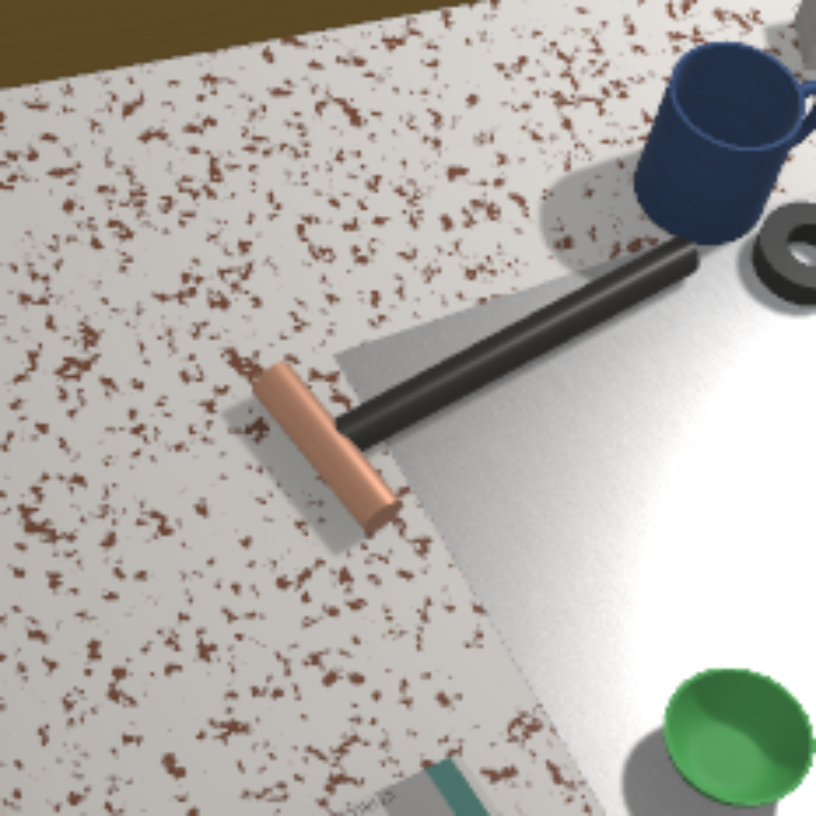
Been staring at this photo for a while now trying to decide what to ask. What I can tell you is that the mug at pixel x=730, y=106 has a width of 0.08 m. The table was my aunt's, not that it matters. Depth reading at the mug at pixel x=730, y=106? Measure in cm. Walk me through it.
Actual span = 8.0 cm, as given
Endpoints: (658, 112), (776, 174)
Span in pixels = √((776 - 658)² + (174 - 112)²) = 133 px
Focal length ≈ 3020 px
Depth = focal length · actual span / span in pixels = 3020 · 8.0 / 133 = 181.7 cm
